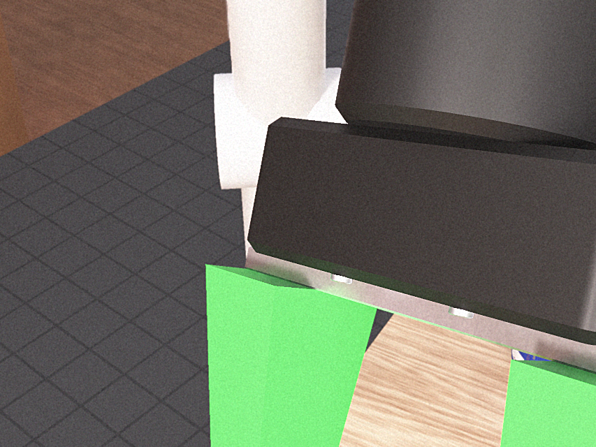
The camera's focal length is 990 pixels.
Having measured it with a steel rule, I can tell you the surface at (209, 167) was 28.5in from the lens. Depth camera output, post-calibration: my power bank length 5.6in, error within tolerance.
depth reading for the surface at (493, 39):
7.2in.
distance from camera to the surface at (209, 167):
28.5in.
